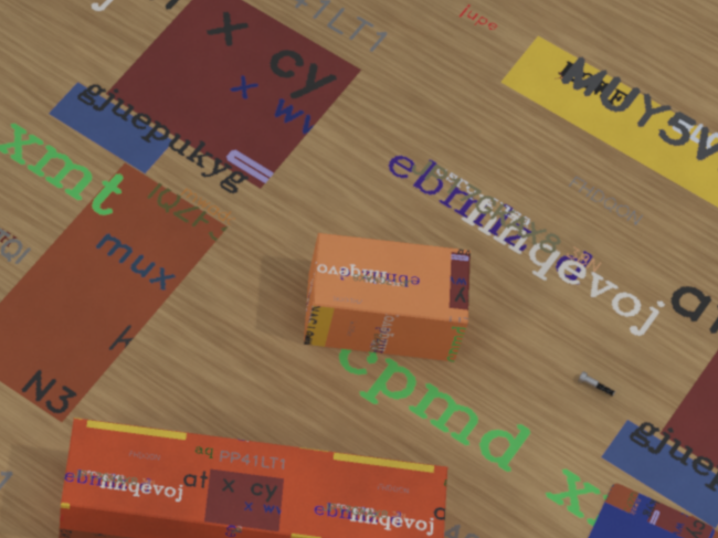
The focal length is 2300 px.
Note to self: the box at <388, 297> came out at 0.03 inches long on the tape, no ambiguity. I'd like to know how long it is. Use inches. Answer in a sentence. It looks closer to 3 inches, so I'd double-check that 0.03 inches.
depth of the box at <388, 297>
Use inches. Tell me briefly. Approximately 45 inches.
